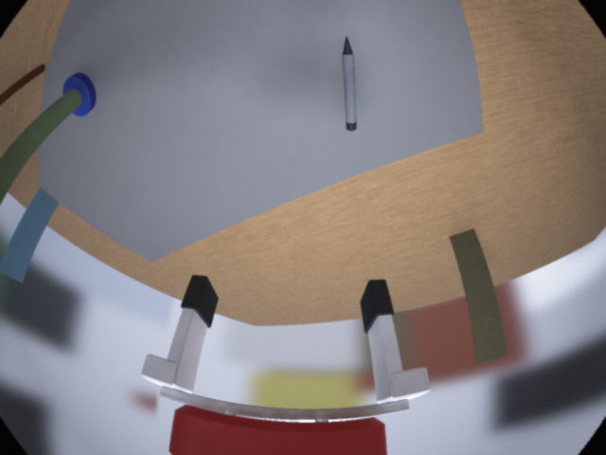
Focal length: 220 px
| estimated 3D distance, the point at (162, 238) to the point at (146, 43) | 582 mm |
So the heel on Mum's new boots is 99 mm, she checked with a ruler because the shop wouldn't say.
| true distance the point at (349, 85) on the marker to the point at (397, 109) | 87 mm |
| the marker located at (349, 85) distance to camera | 245 mm |
